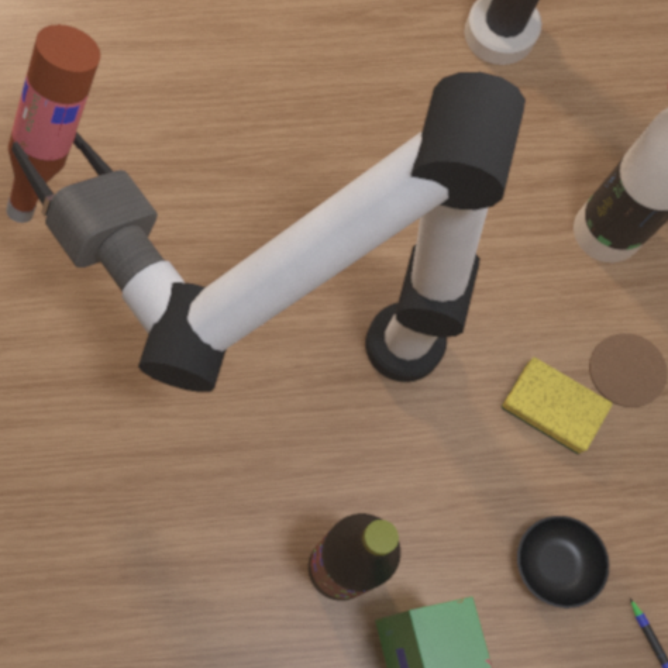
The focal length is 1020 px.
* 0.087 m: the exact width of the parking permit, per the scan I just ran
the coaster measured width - 0.095 m.
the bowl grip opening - 0.104 m.
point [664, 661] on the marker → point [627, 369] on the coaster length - 0.348 m.
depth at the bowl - 1.199 m.
